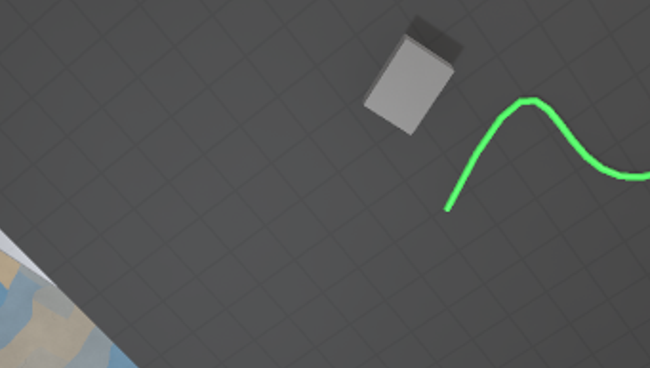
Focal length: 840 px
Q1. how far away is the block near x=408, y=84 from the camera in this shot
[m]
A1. 0.355 m

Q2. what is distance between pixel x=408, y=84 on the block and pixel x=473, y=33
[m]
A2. 0.037 m

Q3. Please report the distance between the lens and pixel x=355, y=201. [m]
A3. 0.388 m

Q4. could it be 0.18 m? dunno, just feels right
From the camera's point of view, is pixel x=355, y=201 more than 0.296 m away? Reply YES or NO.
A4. YES

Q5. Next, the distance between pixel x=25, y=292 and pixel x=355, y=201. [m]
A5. 0.91 m

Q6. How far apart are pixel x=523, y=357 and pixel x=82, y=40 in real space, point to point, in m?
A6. 0.251 m

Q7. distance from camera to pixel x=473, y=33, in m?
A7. 0.362 m

